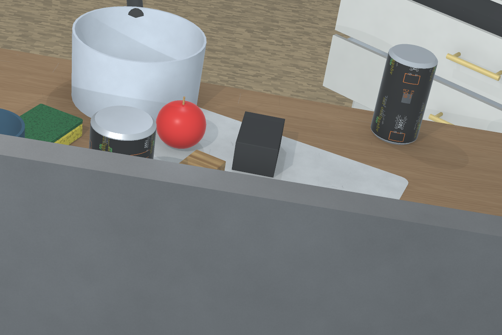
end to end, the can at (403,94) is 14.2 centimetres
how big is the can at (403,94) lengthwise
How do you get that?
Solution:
Physical size ≈ 14.2 cm, as given
Answer: 14.2 cm
